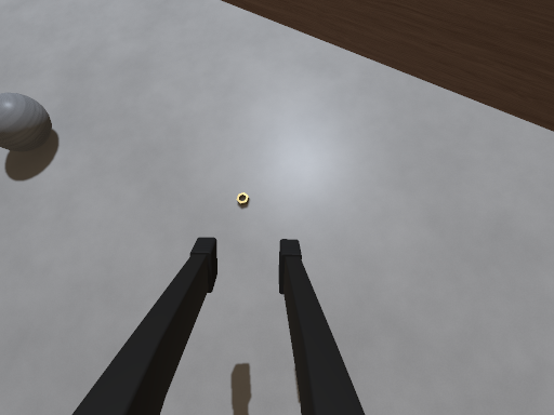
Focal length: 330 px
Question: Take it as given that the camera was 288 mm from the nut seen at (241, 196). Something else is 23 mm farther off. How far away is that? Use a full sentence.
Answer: That comes to 311 mm.

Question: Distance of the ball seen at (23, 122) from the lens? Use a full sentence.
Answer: The ball seen at (23, 122) has a depth from the camera of 302 mm.

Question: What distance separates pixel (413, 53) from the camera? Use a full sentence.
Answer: Relative to the camera, pixel (413, 53) sits at a depth of 1211 mm.

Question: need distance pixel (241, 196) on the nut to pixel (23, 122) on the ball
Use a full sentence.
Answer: A straight line from pixel (241, 196) on the nut to pixel (23, 122) on the ball would be 215 mm long.

